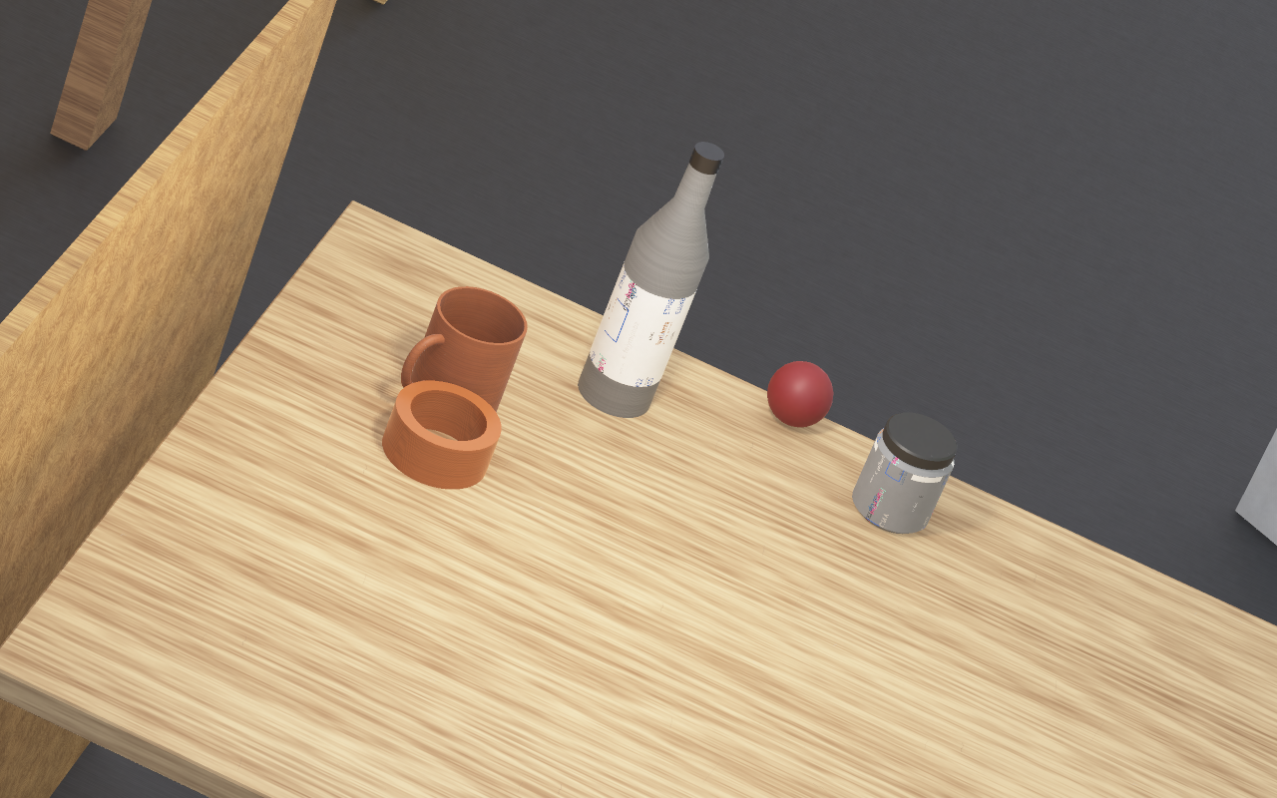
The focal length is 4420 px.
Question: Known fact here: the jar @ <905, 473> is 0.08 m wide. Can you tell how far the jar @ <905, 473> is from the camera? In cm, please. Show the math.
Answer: Actual size = 8.0 cm (given)
Edges: (868, 457), (942, 489)
Size in the image = √((942 - 868)² + (489 - 457)²) = 81 px
Depth = focal length · actual size / size in the image = 4420 · 8.0 / 81 = 436.5 cm
